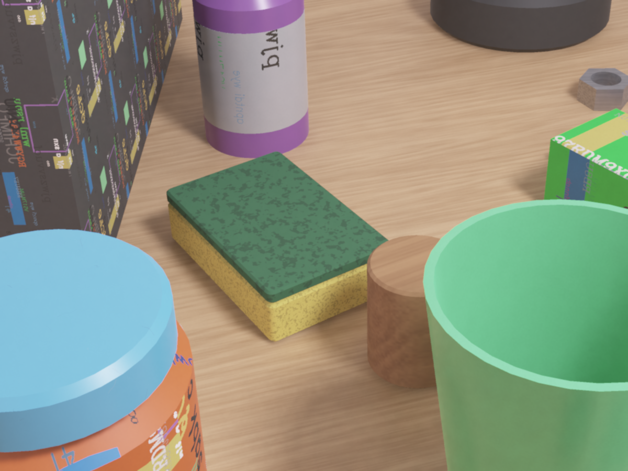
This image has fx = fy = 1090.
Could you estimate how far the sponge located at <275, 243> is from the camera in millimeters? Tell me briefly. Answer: About 468 mm.
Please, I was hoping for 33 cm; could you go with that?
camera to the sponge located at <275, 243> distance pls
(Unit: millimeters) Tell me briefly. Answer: About 468 mm.
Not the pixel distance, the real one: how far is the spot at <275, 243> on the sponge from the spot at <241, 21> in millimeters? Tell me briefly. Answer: approx 128 mm
